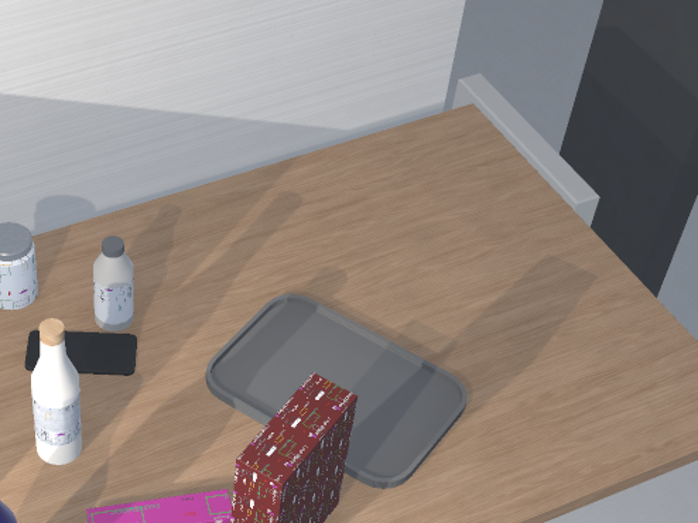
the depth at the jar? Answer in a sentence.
Relative to the camera, the jar sits at a depth of 1.99 metres.

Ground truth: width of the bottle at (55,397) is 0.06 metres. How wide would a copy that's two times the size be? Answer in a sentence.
That comes to 0.12 metres.

